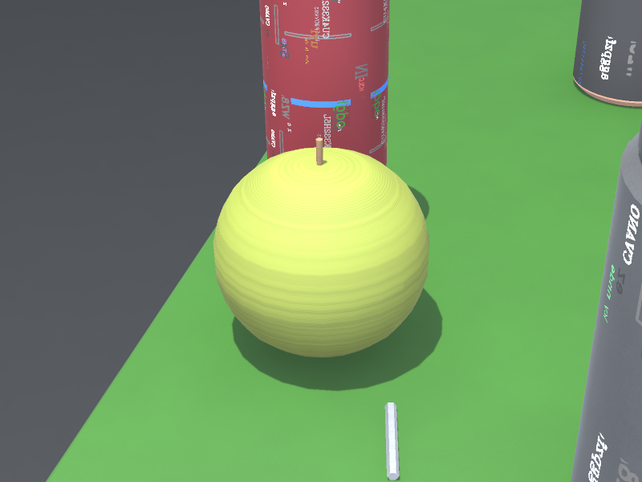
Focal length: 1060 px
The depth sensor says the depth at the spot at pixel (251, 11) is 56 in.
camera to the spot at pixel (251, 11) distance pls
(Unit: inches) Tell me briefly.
Using the given value, 56 in.
